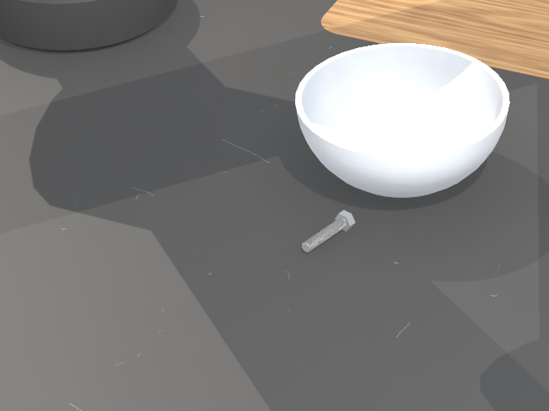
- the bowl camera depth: 90 centimetres.
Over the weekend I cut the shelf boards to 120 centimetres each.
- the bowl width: 9 centimetres.
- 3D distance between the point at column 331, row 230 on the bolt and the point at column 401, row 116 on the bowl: 9 centimetres.
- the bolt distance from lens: 83 centimetres.
